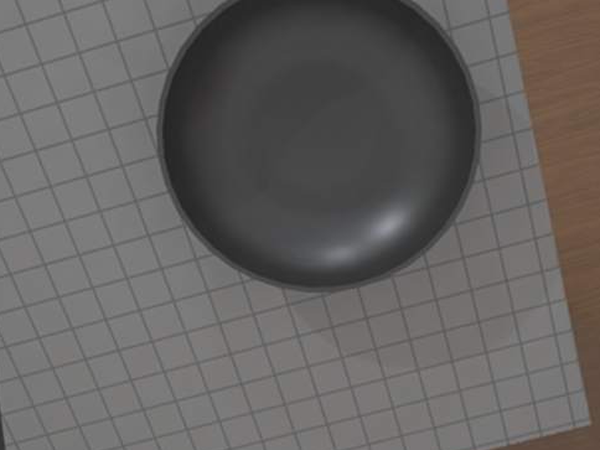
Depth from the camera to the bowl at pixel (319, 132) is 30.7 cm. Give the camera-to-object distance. 30.7 cm
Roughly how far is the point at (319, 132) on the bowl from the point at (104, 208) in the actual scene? About 10.7 cm
